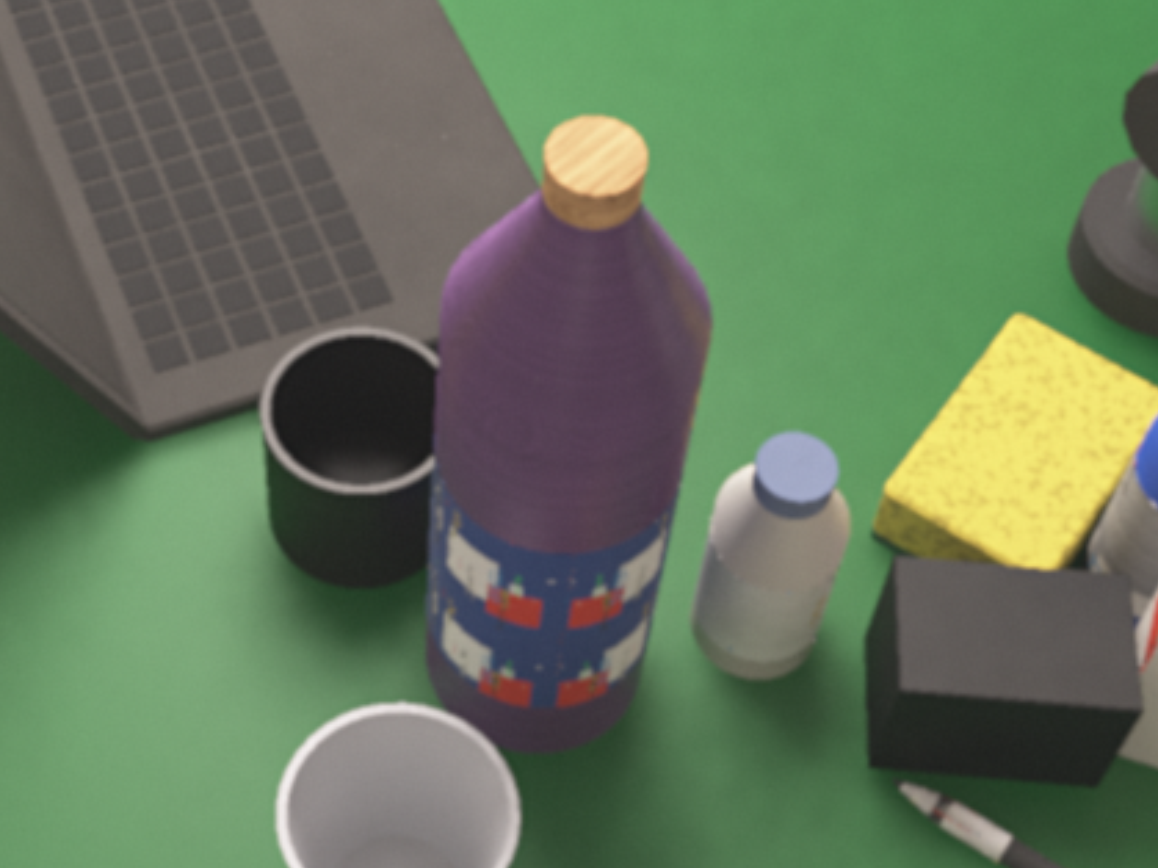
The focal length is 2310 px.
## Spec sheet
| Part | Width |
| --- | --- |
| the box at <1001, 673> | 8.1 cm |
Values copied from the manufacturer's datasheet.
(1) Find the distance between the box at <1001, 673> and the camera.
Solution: 69.5 cm.
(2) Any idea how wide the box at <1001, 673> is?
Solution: 8.1 cm.
